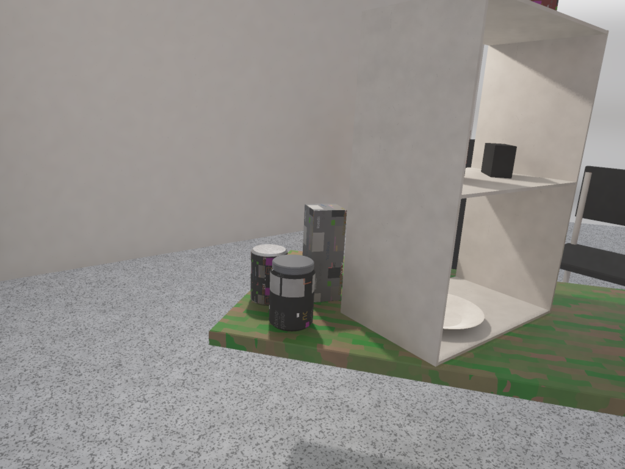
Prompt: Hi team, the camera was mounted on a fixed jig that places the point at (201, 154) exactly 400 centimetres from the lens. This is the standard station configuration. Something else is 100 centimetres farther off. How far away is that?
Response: 500 centimetres

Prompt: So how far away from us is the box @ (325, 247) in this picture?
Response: 111.2 centimetres

